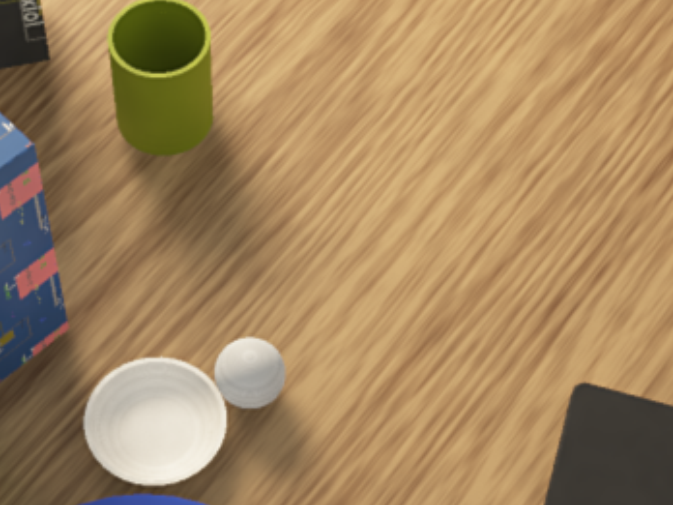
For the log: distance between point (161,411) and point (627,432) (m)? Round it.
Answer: 0.28 metres
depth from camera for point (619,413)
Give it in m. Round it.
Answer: 1.04 metres
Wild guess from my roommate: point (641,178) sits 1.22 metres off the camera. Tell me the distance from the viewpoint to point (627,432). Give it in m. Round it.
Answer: 1.03 metres
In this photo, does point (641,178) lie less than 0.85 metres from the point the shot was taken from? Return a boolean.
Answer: false
